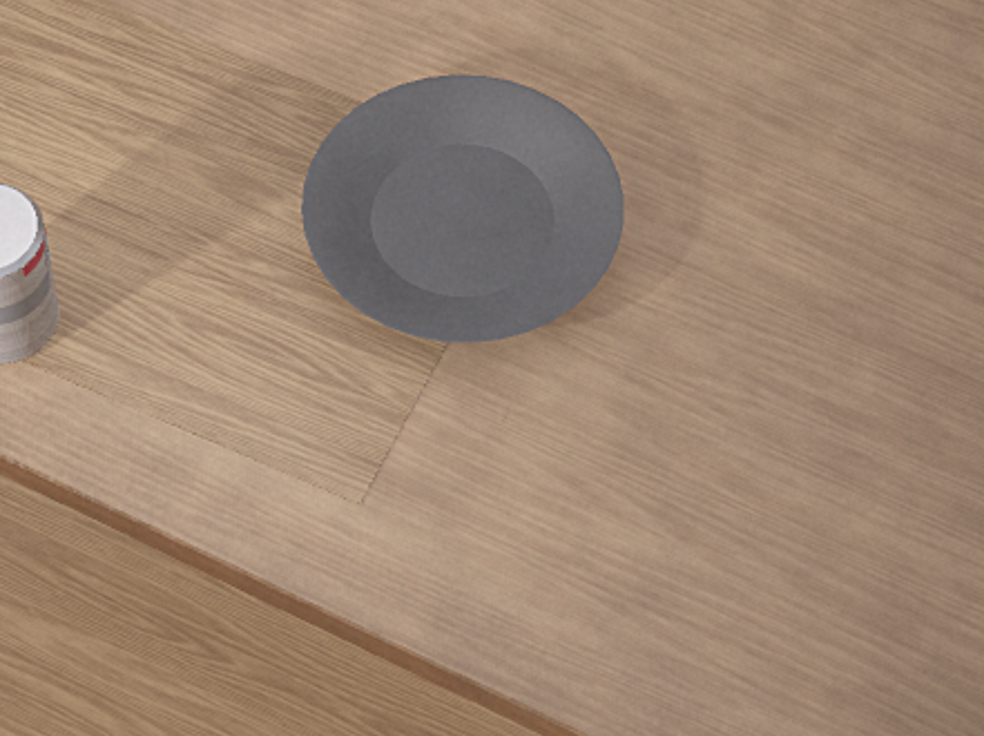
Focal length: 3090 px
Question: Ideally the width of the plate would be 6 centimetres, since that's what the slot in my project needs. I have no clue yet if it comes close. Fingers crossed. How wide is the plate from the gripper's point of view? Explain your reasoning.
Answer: Distance from the camera ~ 206.6 cm
Opposite edges: (302, 208), (623, 208)
Size in pixels = 623 - 302 = 321 px
True size = distance from the camera * size in pixels / focal length = 206.6 * 321 / 3090 = 21.5 cm
